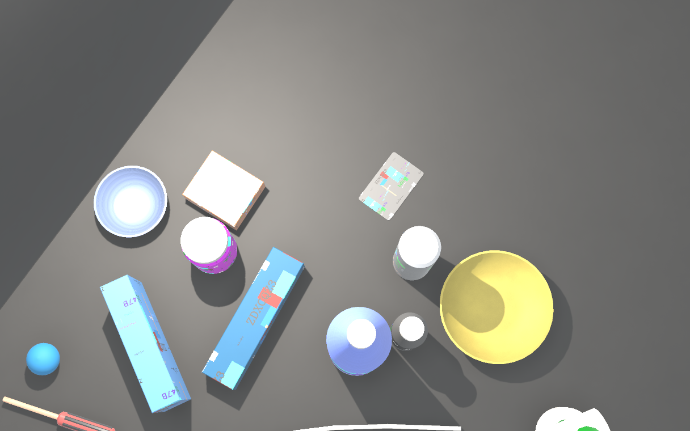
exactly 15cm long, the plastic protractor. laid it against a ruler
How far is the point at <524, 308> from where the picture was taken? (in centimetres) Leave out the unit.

120.5

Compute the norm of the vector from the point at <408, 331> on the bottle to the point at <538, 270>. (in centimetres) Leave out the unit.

21.5

